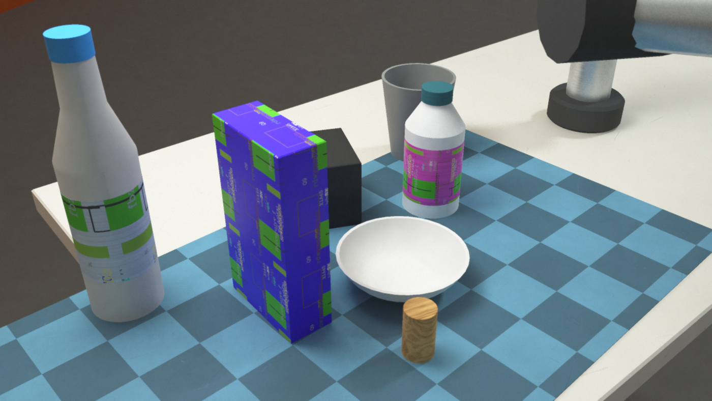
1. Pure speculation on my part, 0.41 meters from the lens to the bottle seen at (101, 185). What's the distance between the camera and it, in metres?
The camera is separated from the bottle seen at (101, 185) by 0.489 meters.
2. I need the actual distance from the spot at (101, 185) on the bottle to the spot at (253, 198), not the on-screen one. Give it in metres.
The 3D distance between the spot at (101, 185) on the bottle and the spot at (253, 198) comes to 0.108 meters.
